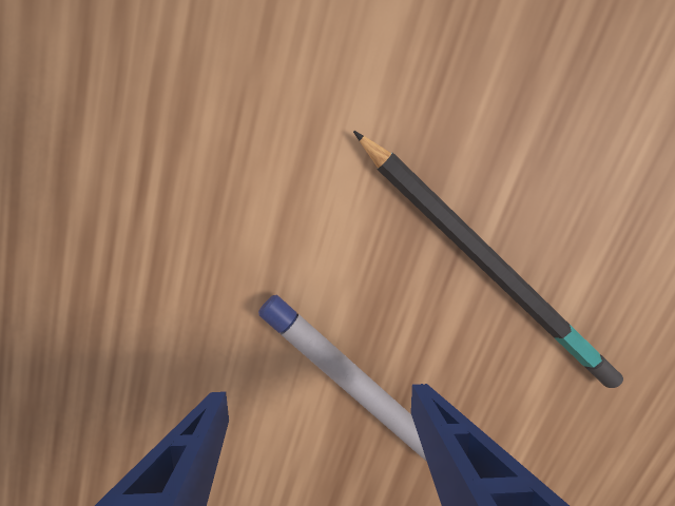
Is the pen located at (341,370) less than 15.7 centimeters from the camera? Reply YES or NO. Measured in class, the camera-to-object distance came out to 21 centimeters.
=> NO
